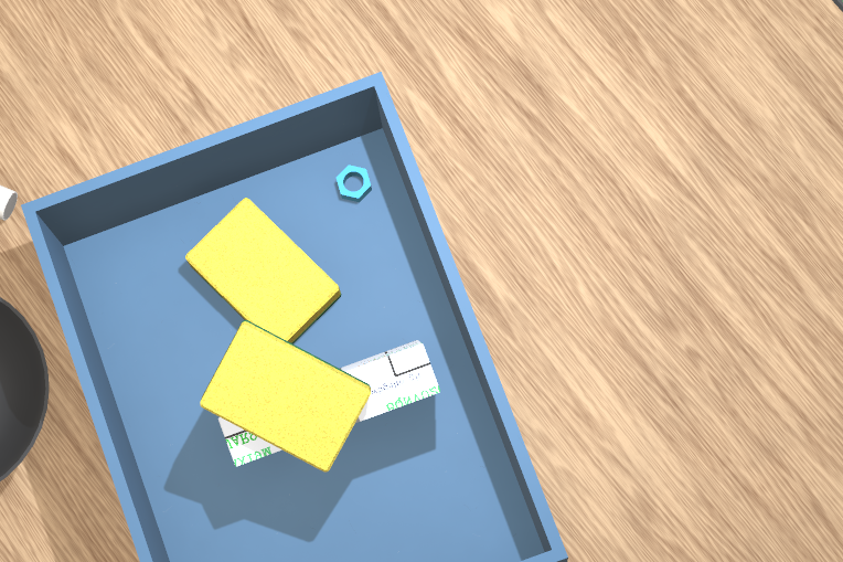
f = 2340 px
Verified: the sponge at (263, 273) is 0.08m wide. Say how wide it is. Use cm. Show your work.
Physical span = 8.0 cm (your figure)
Answer: 8.0 cm
